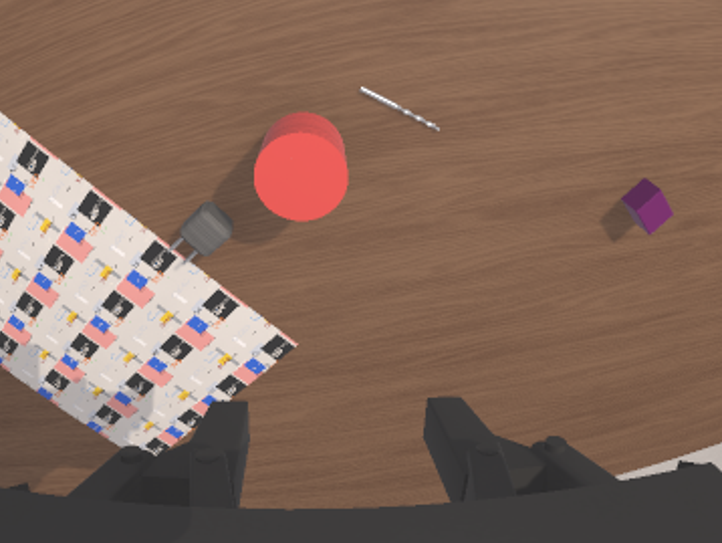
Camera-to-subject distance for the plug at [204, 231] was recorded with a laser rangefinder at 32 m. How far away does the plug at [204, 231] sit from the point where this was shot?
That 32 m doesn't fit this picture. I'd estimate 0.307 m.
